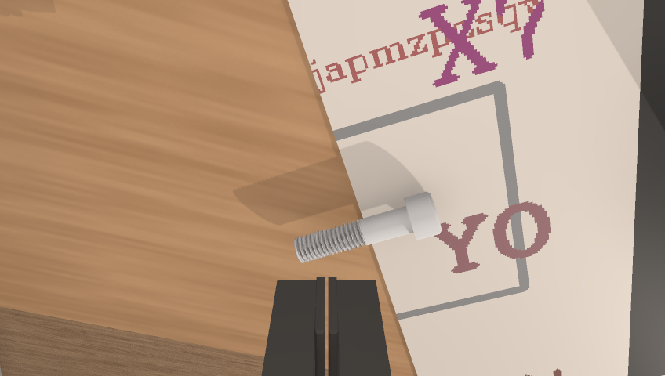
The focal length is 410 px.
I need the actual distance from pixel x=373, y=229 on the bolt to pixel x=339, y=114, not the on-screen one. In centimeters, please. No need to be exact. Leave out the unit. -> 4
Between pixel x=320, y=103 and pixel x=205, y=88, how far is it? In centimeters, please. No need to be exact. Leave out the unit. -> 4
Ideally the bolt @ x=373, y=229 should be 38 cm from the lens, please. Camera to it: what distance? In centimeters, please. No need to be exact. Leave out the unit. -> 14
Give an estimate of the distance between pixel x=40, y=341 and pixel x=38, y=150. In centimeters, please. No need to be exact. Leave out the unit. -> 153
